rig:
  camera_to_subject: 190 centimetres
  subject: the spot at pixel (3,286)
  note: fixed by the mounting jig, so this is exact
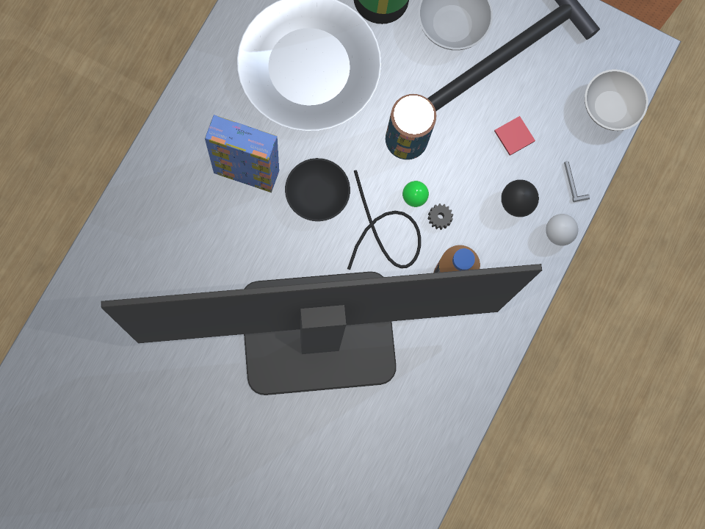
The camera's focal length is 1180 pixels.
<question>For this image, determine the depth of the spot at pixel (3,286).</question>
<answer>190 centimetres</answer>
